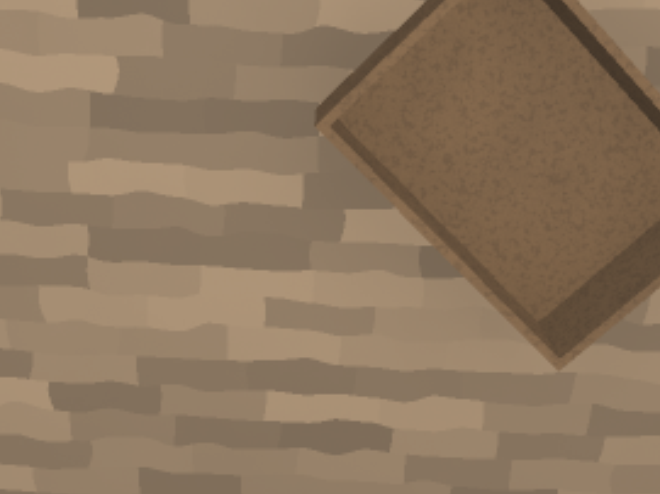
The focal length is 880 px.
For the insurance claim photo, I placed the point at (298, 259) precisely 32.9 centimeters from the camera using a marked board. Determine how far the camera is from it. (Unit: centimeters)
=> 32.9 centimeters.
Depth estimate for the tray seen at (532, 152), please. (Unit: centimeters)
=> 31.2 centimeters.
